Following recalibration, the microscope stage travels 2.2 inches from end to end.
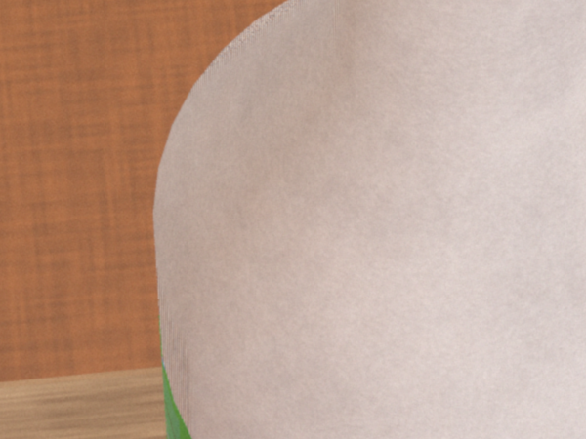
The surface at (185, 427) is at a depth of 16.2 inches.
